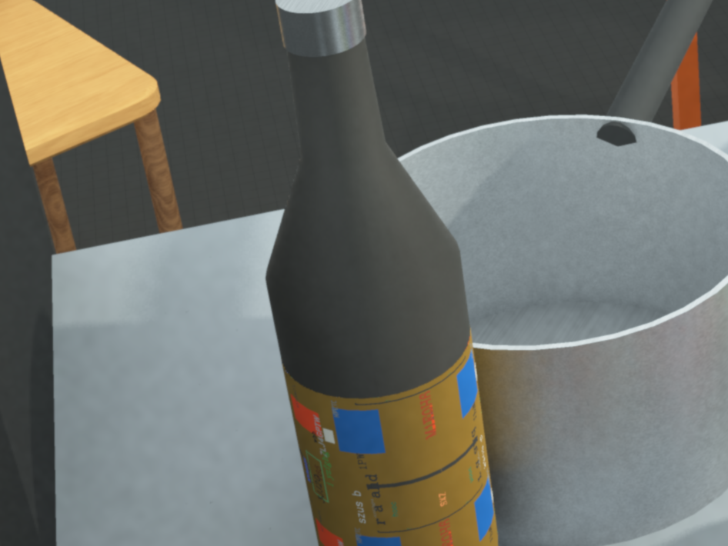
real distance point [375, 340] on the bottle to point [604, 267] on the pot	313 mm
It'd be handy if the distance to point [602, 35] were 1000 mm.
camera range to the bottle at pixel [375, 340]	694 mm
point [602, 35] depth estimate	3066 mm
